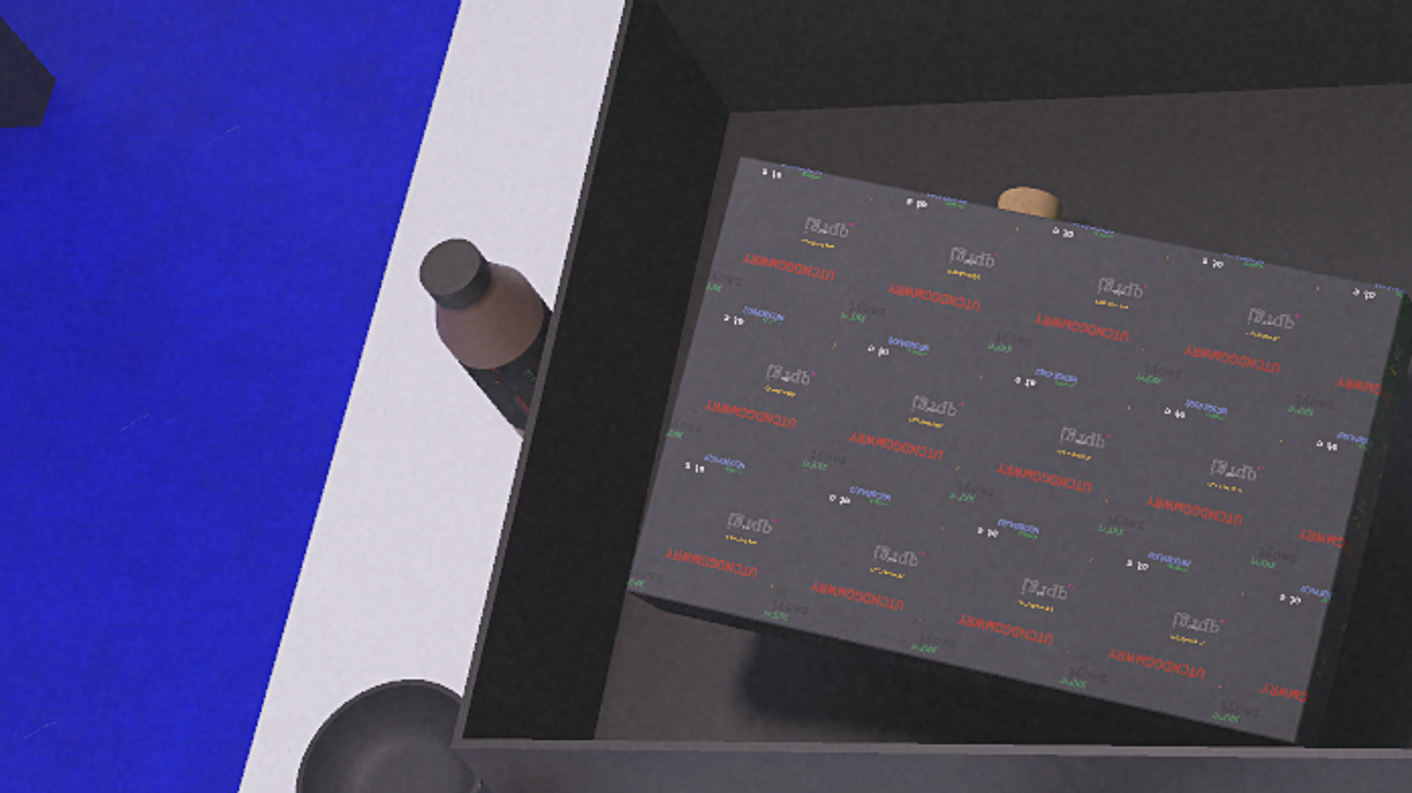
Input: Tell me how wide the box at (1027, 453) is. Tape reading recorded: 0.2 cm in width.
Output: That 0.2 cm doesn't fit this picture. I'd estimate 0.2 meters.
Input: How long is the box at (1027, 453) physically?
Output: 0.3 meters
